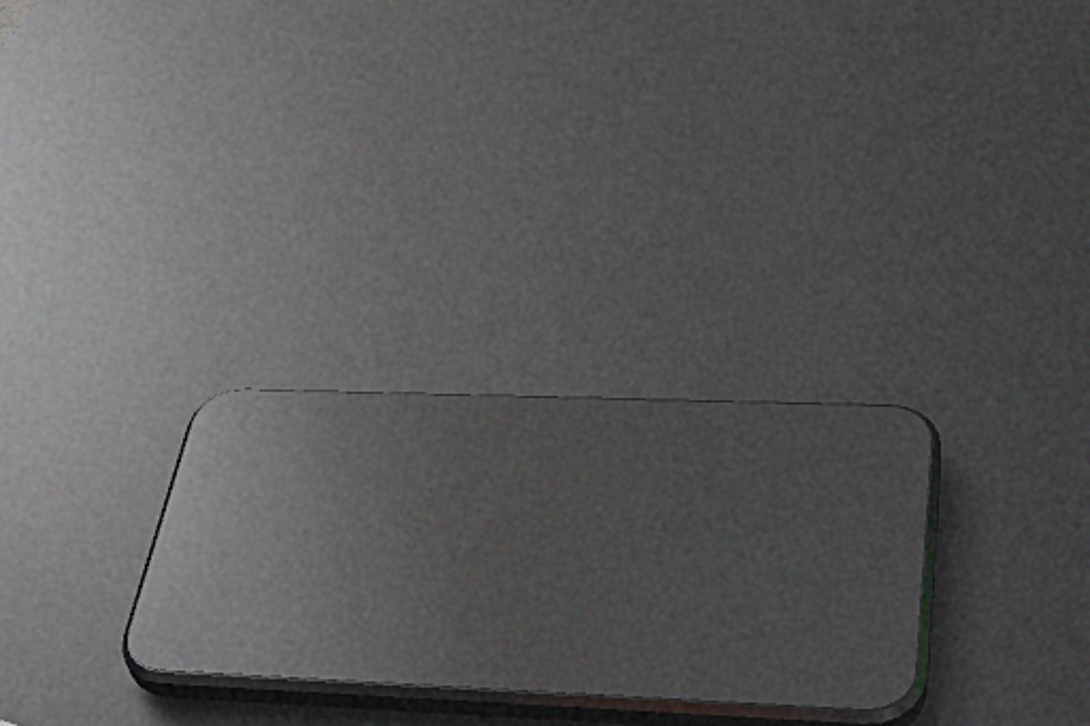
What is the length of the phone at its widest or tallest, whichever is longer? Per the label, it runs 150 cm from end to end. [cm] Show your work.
150 cm can't be right, so I'll go by the picture.
Distance from the camera ≈ 46.3 cm
Endpoints: (156, 529), (932, 575)
Size in the image = √((932 − 156)² + (575 − 529)²) = 777 px
Focal length ≈ 2380 px
True size = distance from the camera × size in the image ÷ focal length = 46.3 × 777 ÷ 2380 = 15.1 cm
